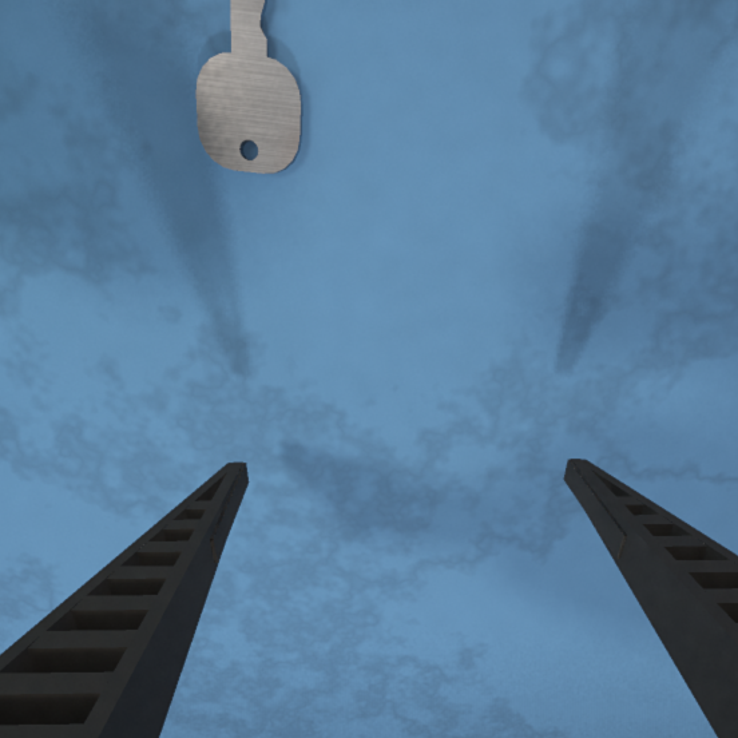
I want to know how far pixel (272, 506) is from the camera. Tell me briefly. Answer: 13.2 cm from the camera.
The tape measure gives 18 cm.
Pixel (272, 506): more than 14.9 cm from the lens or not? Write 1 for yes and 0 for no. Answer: 1
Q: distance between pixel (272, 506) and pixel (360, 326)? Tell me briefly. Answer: It comes to 8.7 cm.
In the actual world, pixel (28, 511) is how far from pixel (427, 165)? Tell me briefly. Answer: Straight line: 20.7 cm.
